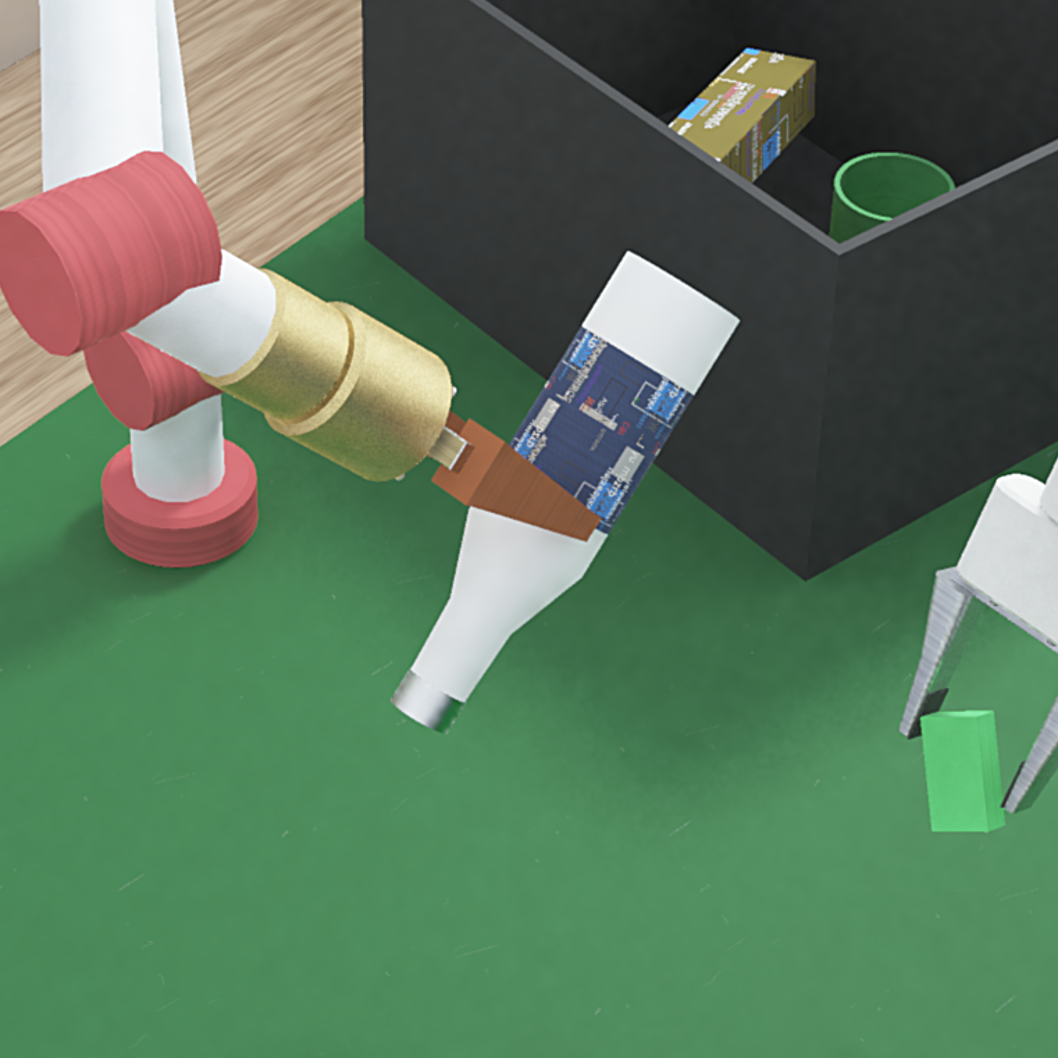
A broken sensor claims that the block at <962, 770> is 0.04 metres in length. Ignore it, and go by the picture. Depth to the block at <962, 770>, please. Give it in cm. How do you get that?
Real size ≈ 5.5 cm
Edge pixels: (956, 711), (968, 830)
Size in pixels = √((968 − 956)² + (830 − 711)²) = 120 px
Focal length ≈ 3210 px
Depth = focal length × real size / size in pixels = 3210 × 5.5 / 120 = 147.1 cm
